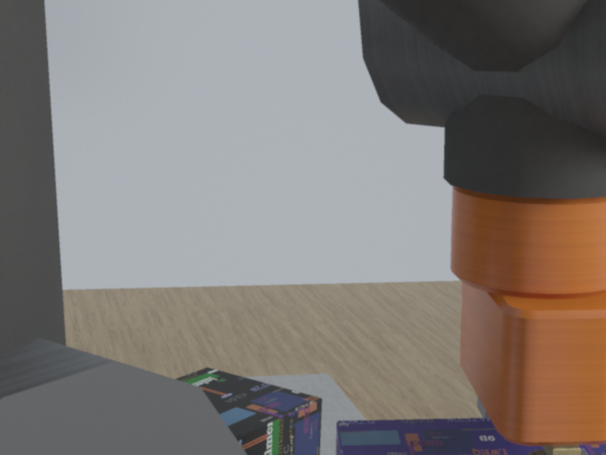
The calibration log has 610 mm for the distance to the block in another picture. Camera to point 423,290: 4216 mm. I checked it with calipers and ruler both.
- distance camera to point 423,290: 4216 mm
